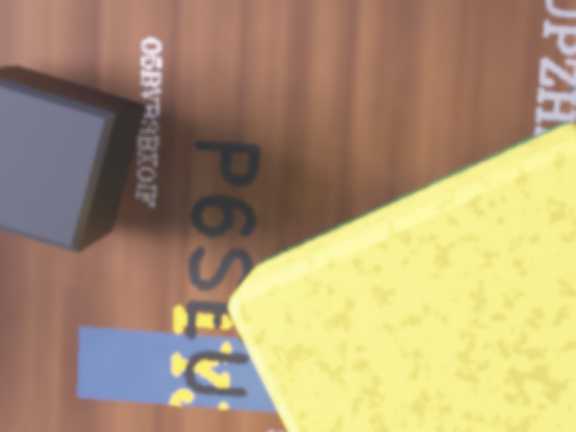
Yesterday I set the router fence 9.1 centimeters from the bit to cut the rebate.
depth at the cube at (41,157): 23.8 centimeters
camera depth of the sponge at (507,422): 22.8 centimeters
